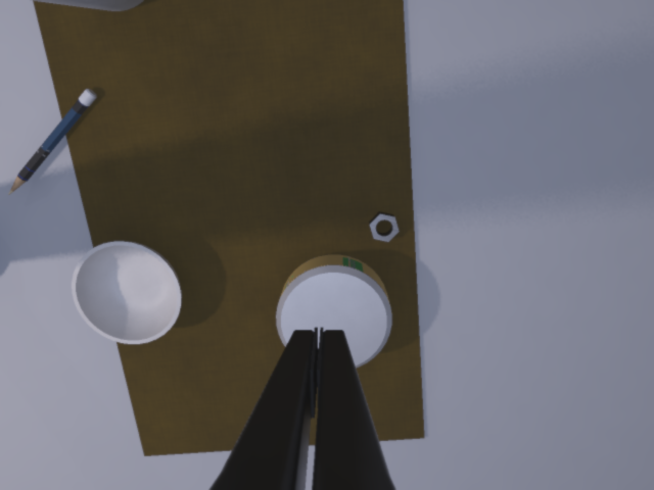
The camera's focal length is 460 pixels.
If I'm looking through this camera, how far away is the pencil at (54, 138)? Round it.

Relative to the camera, the pencil at (54, 138) sits at a depth of 33 centimetres.

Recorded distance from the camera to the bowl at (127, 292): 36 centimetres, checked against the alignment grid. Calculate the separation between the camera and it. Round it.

The camera sees the bowl at (127, 292) at a depth of 36 centimetres.

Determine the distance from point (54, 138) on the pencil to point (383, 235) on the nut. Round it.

Going straight from point (54, 138) on the pencil to point (383, 235) on the nut covers 25 centimetres.

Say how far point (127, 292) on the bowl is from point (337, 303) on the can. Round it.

A string stretched from point (127, 292) on the bowl to point (337, 303) on the can would measure 17 centimetres.

